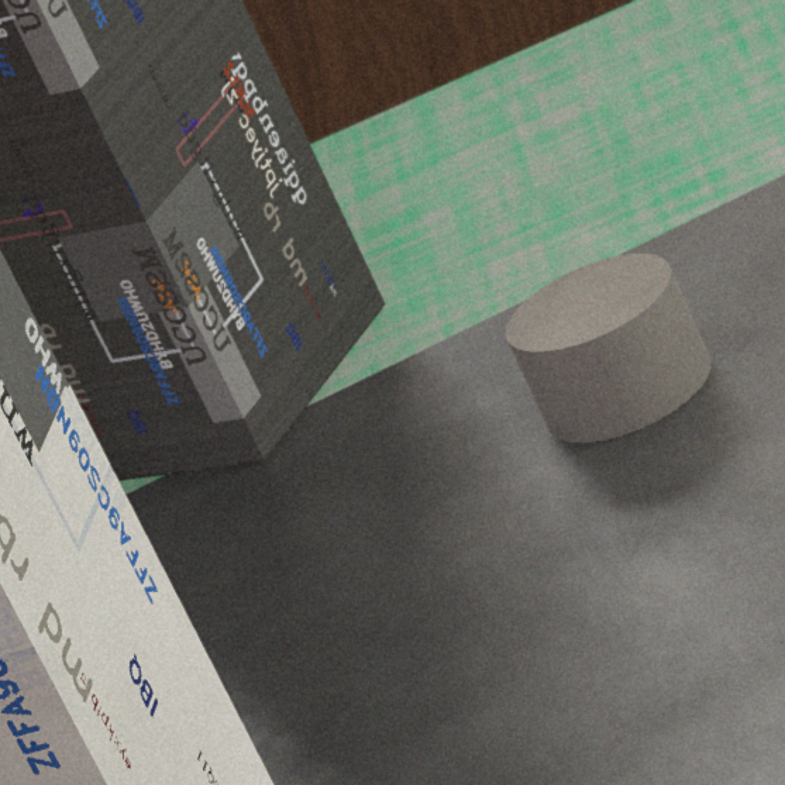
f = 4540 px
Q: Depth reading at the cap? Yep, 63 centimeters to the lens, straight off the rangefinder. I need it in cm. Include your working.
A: Depth = 63.0 cm (given)
So the depth is 63.0 cm.
